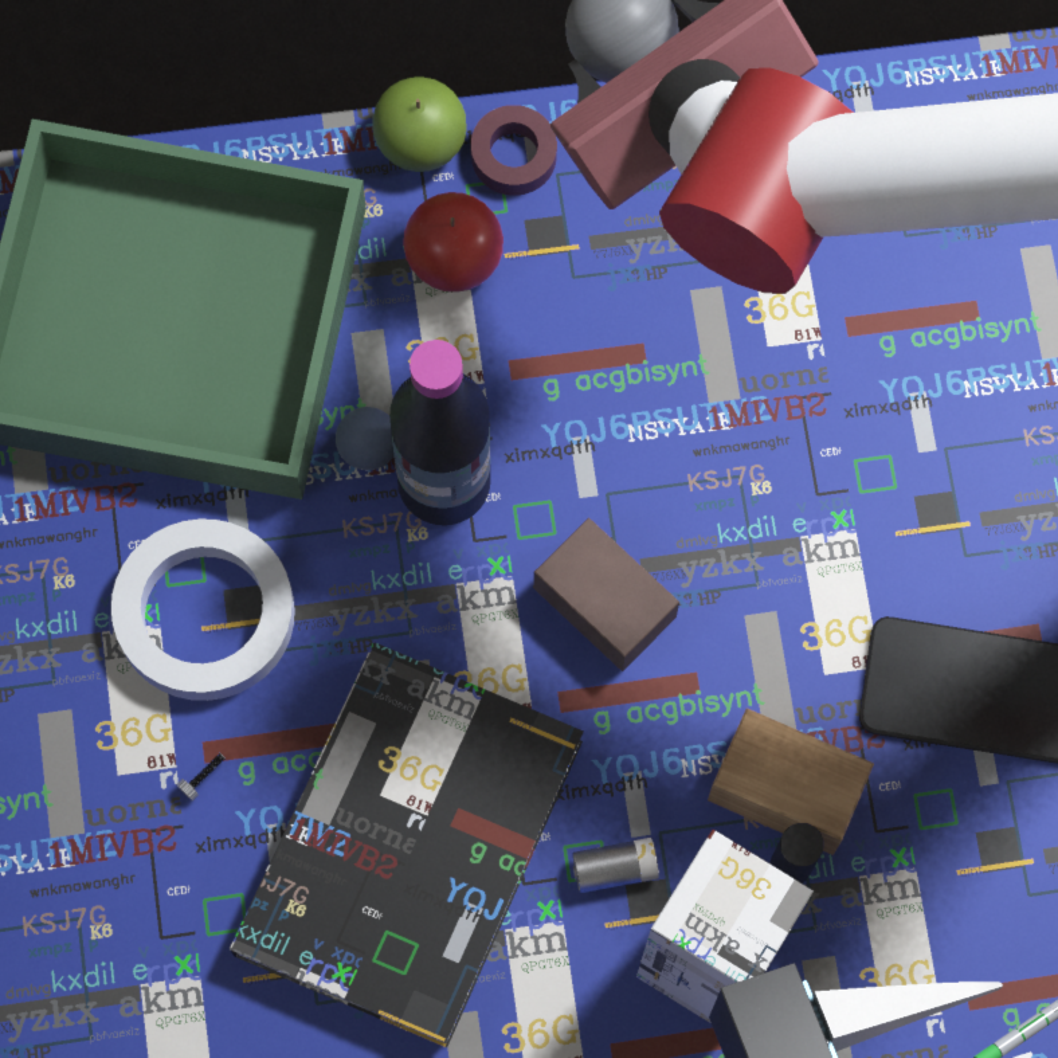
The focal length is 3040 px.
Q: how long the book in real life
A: 0.21 meters
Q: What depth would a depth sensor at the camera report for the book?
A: 1.87 meters
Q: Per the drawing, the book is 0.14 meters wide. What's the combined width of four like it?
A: 0.56 meters
